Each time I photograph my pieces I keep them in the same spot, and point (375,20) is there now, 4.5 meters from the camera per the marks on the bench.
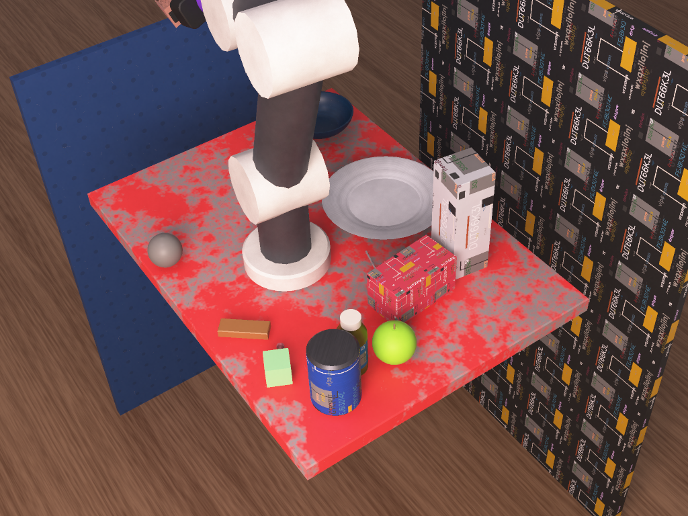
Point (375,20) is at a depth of 4.5 meters.
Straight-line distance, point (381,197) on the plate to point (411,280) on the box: 0.32 meters.
